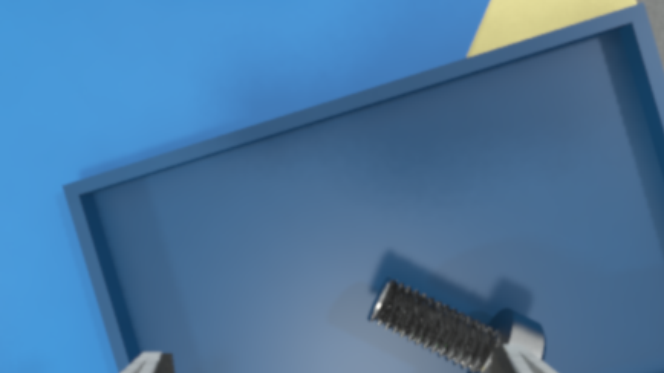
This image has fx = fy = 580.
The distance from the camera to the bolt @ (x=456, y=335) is 22 centimetres.
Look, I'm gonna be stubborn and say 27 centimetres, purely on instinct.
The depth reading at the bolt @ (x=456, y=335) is 22 centimetres.
